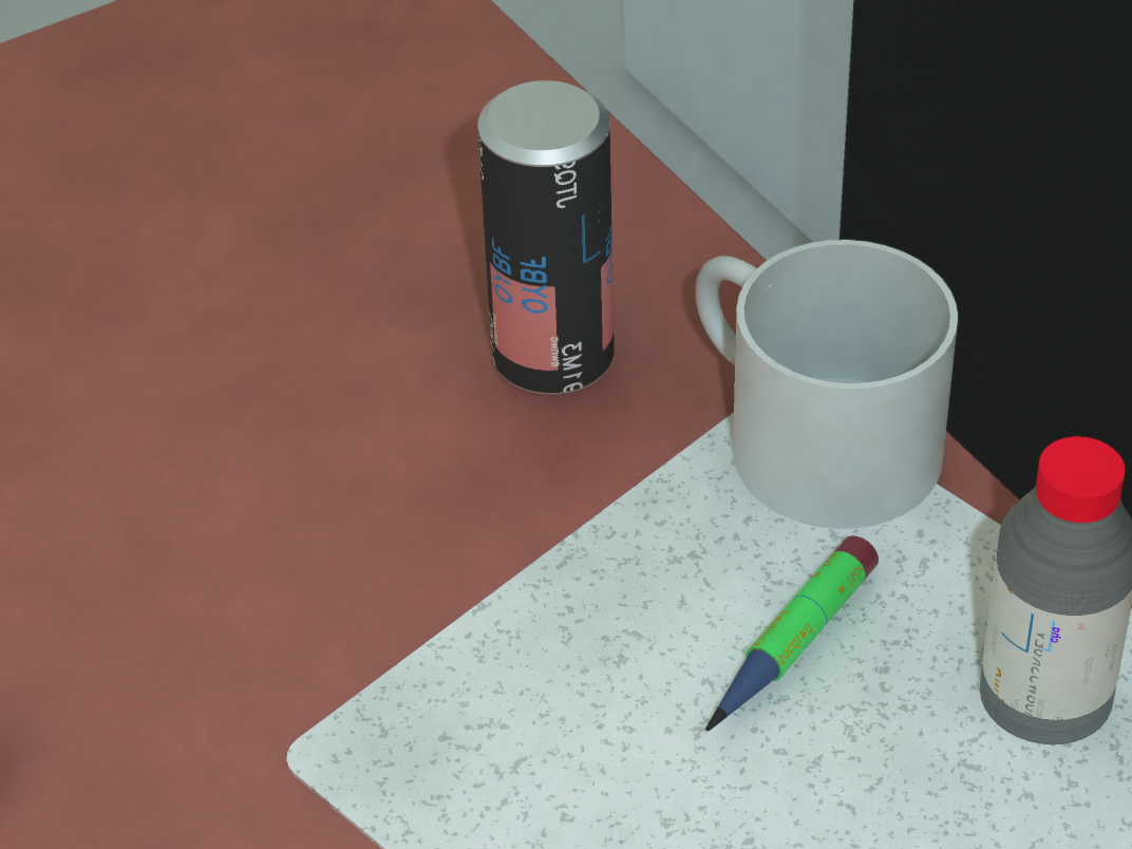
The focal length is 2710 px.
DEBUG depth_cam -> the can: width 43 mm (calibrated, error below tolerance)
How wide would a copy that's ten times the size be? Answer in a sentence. That comes to 430 mm.
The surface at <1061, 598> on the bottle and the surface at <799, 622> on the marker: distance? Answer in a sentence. It comes to 100 mm.
